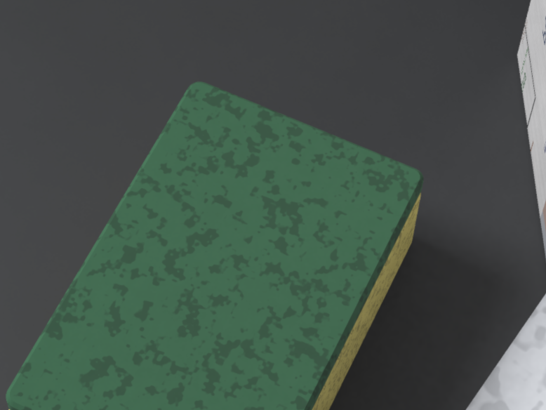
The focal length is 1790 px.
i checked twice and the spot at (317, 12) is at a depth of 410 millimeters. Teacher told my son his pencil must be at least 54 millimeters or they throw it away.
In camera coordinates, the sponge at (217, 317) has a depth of 340 millimeters.
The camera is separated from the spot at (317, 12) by 410 millimeters.
